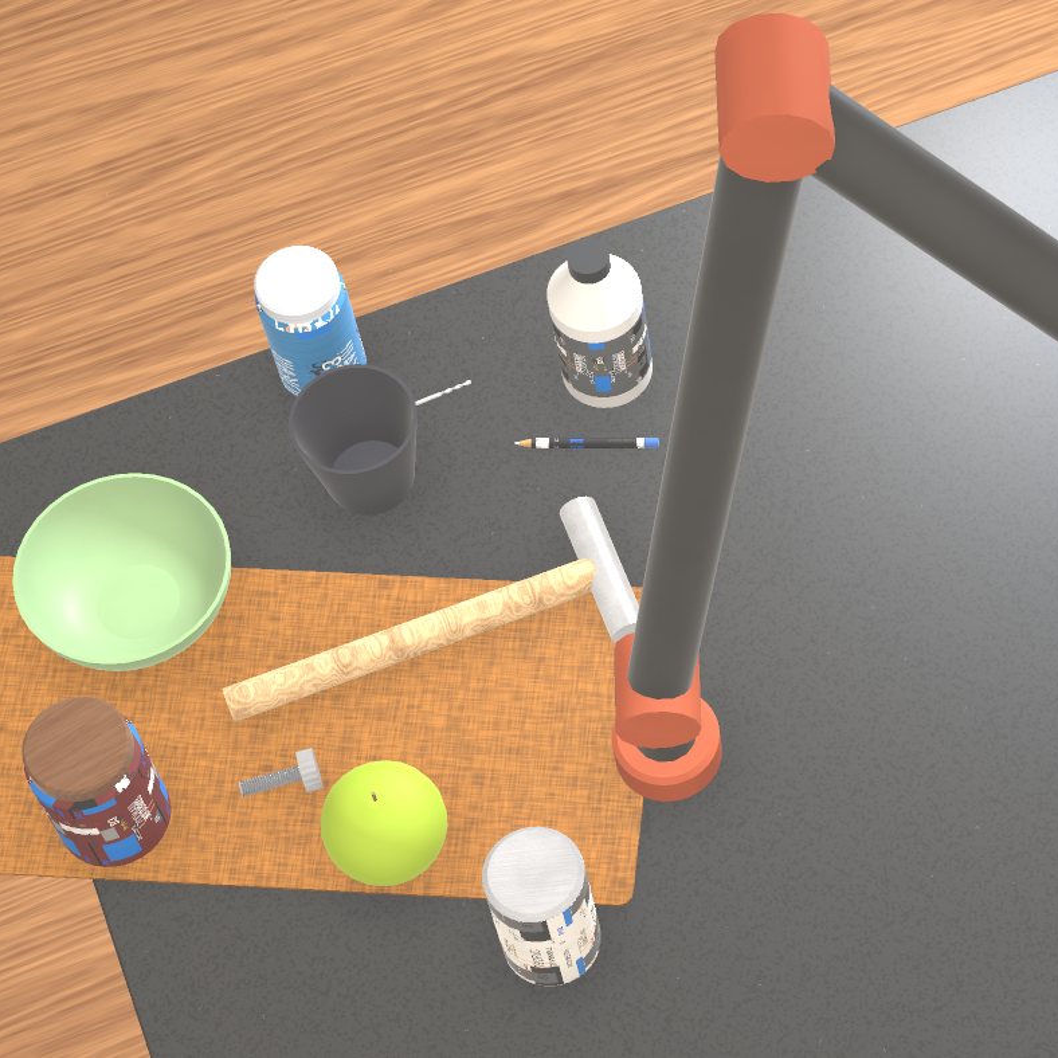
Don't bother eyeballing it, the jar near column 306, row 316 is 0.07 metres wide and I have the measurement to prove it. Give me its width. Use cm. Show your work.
Actual size = 7.0 cm (your figure)
There's nothing to calculate: the width is 7.0 cm.
